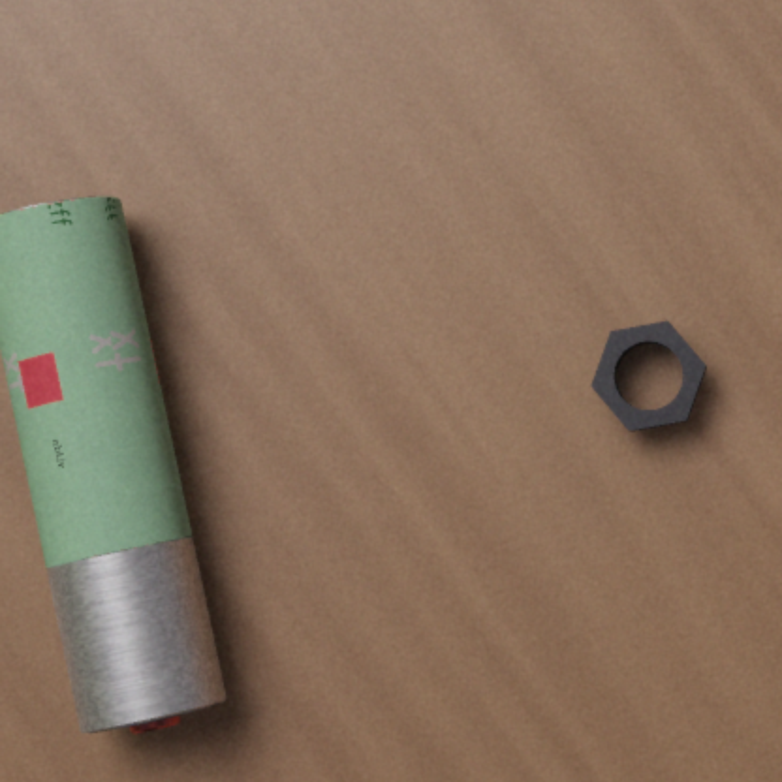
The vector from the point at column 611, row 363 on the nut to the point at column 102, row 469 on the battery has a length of 6.4 cm.
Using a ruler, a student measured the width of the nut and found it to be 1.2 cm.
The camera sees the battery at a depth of 34.7 cm.
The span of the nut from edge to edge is 1.2 cm.
